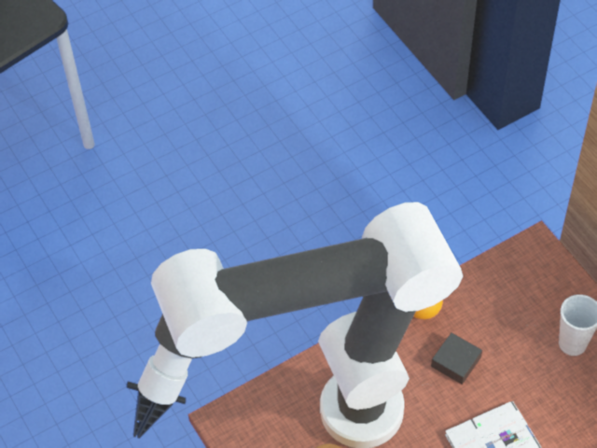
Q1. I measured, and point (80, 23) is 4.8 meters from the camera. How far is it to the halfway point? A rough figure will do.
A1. 2.4 meters

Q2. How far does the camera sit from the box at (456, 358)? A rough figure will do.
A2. ~3 meters

